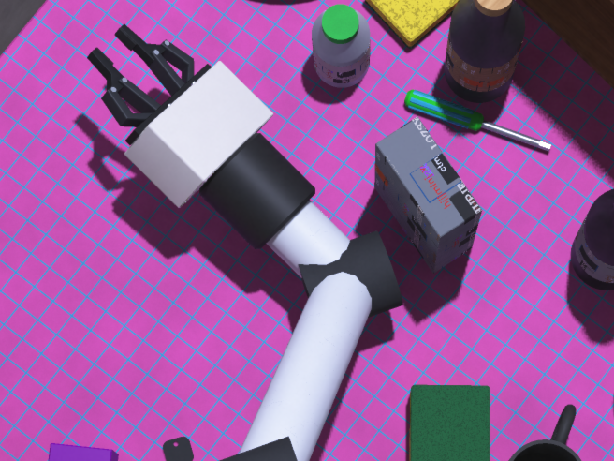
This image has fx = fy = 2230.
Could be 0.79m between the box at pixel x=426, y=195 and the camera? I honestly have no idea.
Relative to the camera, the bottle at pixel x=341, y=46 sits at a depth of 1.81m.
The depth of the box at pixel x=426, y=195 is 1.72m.
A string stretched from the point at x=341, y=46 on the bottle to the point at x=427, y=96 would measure 0.11m.
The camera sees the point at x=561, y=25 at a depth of 1.91m.
